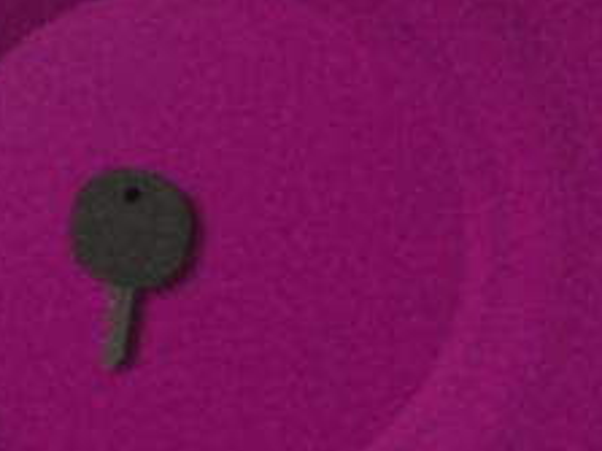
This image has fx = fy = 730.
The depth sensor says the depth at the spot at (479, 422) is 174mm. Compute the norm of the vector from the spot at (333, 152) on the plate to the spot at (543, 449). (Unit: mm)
roughly 81mm
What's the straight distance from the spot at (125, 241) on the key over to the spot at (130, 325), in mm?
roughly 21mm
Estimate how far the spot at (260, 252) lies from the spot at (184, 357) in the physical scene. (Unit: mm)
roughly 30mm
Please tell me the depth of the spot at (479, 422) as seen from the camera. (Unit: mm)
174mm
